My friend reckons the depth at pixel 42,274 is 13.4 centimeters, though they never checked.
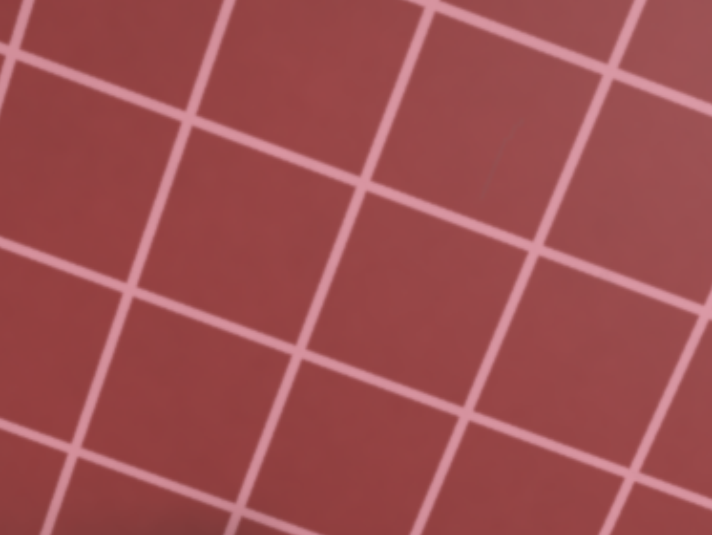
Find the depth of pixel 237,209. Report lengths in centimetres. about 12.3 centimeters
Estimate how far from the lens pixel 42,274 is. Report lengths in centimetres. about 12.3 centimeters
